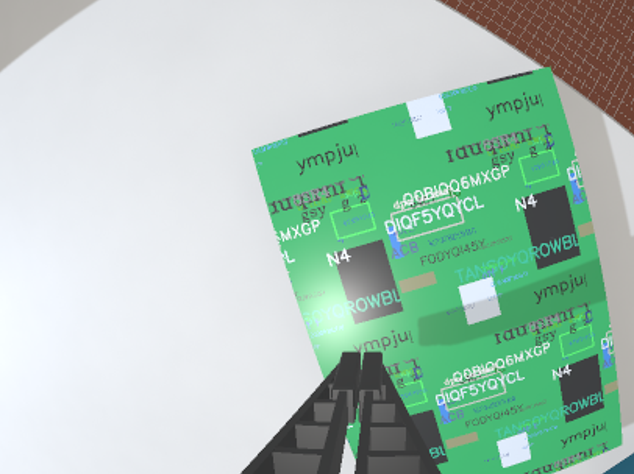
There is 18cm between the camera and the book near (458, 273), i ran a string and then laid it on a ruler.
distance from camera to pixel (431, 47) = 18.6cm.
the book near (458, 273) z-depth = 18cm.
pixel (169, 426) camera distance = 23.2cm.
